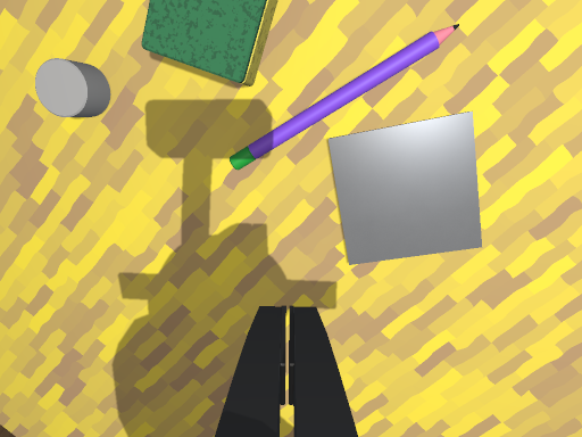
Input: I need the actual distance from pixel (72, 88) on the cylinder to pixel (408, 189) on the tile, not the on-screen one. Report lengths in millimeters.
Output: 206 millimeters
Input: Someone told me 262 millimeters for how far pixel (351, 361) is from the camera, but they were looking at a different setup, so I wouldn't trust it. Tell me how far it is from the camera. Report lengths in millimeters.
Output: 271 millimeters
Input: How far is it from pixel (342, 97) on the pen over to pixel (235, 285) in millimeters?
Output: 144 millimeters
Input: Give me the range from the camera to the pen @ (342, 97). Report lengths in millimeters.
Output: 214 millimeters
